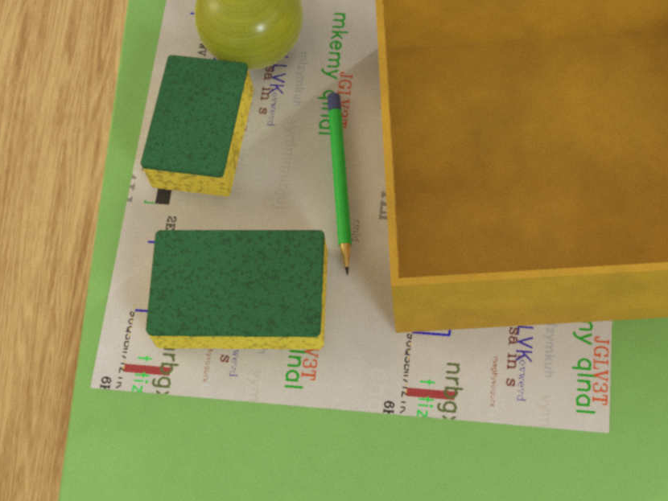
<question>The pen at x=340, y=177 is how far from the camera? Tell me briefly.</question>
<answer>It's 884 mm away.</answer>
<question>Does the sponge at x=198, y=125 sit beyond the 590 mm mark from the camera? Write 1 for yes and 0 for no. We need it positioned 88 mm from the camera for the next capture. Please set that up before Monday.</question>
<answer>1</answer>
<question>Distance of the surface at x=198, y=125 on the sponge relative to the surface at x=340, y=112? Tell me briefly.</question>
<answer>Roughly 105 mm in a straight line.</answer>
